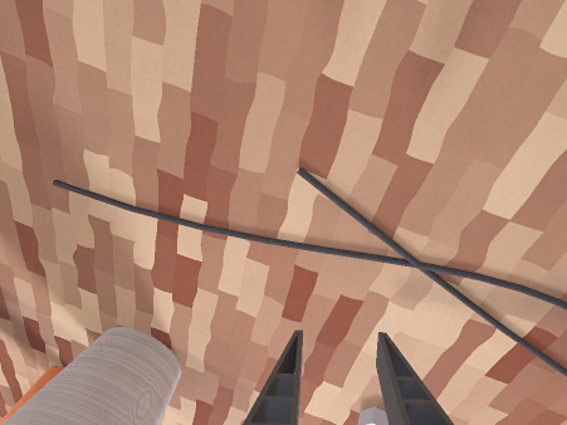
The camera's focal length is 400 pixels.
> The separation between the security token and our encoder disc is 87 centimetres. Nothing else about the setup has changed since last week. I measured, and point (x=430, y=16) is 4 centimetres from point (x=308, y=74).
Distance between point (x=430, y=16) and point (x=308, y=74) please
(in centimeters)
4 cm.
